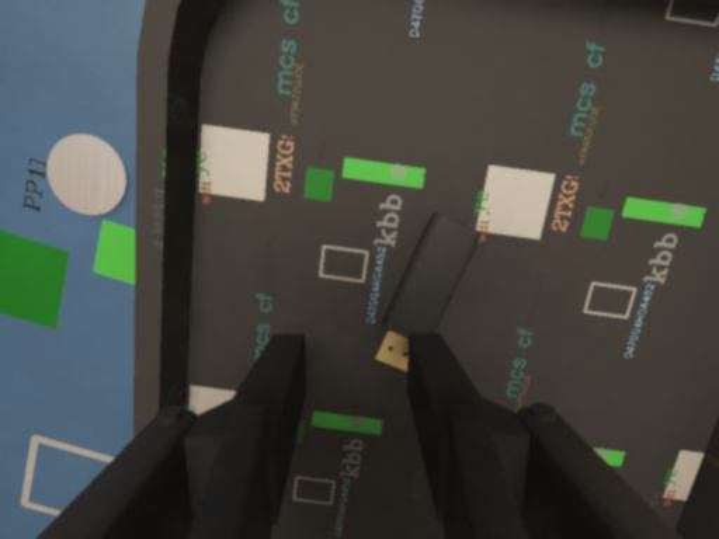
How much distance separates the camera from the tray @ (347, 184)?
14 centimeters

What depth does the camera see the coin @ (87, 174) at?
14 centimeters

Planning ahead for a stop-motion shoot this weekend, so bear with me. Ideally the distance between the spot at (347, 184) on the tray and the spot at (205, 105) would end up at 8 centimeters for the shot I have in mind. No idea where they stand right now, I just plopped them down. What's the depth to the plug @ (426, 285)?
13 centimeters

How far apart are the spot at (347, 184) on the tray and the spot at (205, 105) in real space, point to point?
5 centimeters

